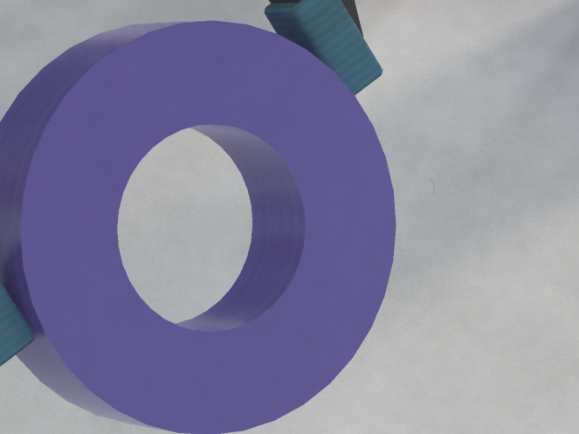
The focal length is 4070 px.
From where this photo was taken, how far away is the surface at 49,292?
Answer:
About 61.5 cm from the camera.
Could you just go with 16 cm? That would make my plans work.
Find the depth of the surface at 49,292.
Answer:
I'd estimate 61.5 cm.
